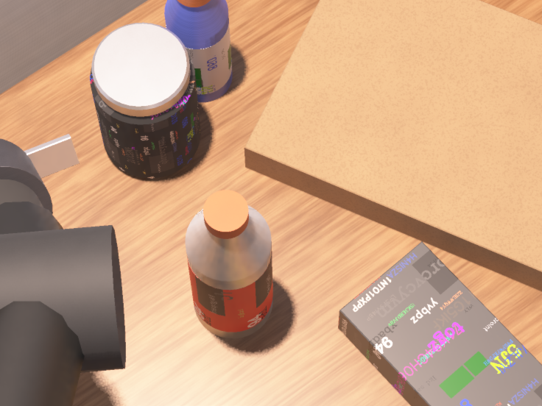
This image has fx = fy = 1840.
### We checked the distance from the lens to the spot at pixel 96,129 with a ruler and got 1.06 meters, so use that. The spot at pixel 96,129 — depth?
1.06 meters

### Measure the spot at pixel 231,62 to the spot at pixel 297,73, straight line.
0.04 meters

